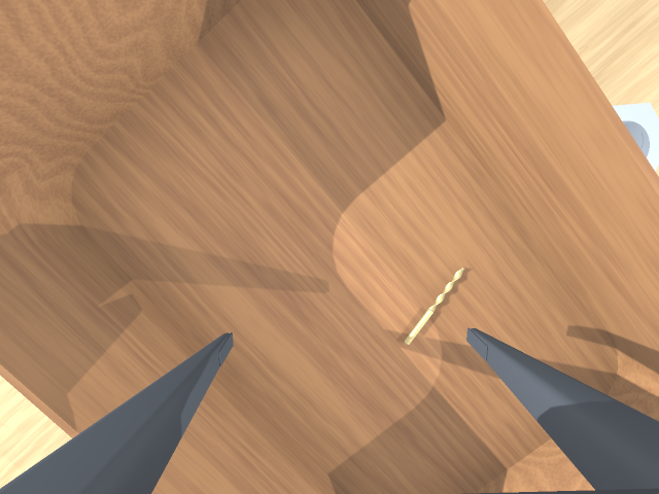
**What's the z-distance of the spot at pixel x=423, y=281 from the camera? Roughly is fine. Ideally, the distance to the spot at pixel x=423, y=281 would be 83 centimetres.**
about 16 centimetres

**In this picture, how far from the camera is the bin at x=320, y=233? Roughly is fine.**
about 16 centimetres

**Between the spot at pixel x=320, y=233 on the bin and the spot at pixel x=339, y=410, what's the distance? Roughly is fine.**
about 11 centimetres

